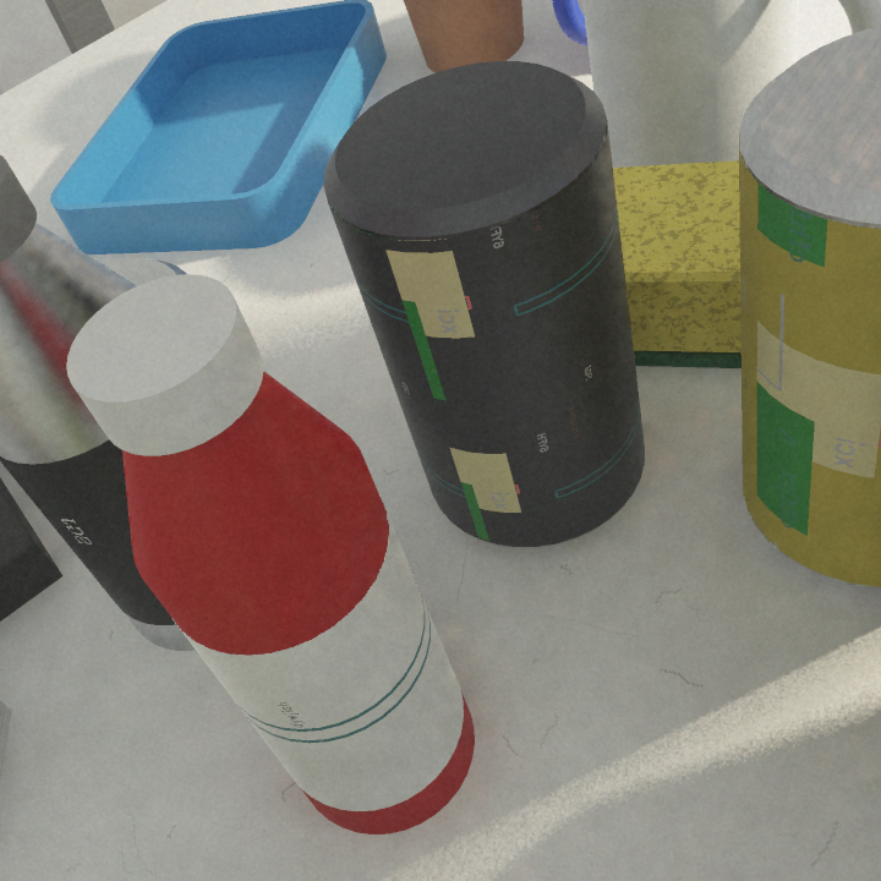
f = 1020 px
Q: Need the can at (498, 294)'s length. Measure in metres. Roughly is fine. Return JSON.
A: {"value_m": 0.13}
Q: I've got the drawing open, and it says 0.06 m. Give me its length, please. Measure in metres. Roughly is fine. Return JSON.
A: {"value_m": 0.06}
